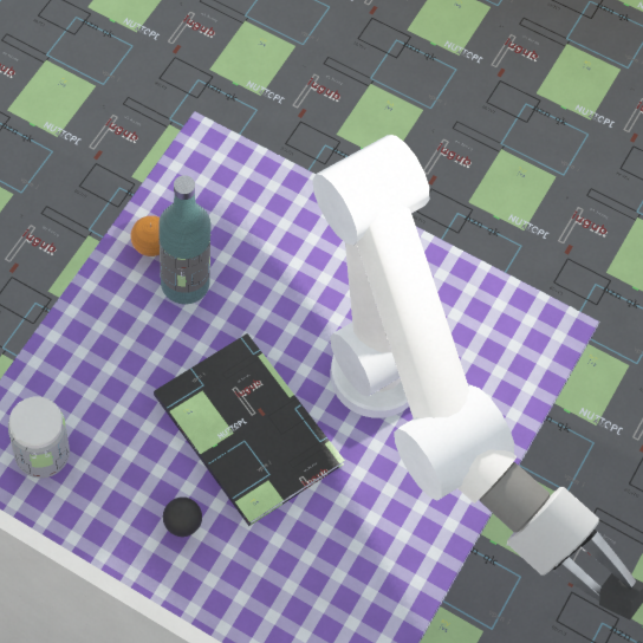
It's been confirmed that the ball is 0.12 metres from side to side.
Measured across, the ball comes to 0.12 metres.
